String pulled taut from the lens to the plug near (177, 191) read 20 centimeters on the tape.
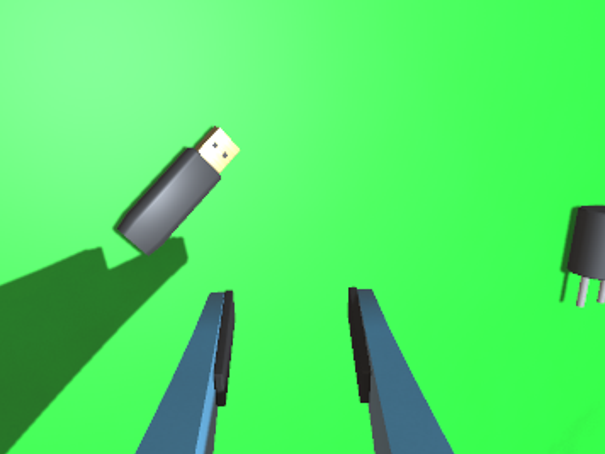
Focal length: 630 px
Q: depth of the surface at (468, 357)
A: 30.6 centimeters
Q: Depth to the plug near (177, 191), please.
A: 20 centimeters
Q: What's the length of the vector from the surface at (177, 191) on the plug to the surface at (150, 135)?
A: 2 centimeters
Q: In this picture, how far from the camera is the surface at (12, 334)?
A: 19 centimeters
